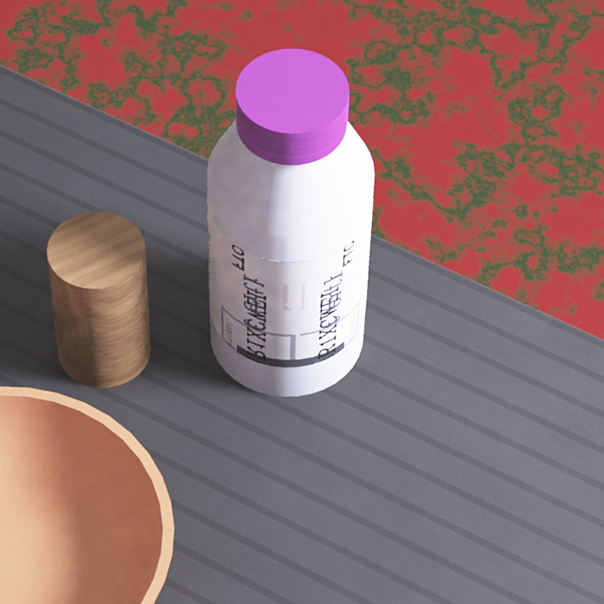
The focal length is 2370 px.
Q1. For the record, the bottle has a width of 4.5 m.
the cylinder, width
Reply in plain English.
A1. It measures about 2.7 cm.

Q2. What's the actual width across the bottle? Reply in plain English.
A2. 4.5 m can't be right. It looks like about 4.5 cm.

